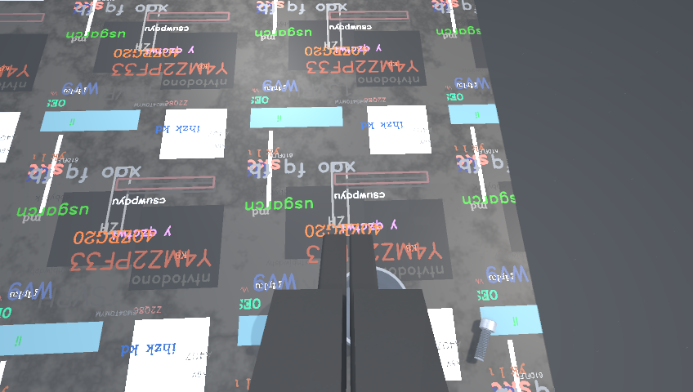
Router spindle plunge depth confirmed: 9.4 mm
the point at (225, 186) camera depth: 544 mm
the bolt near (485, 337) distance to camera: 470 mm
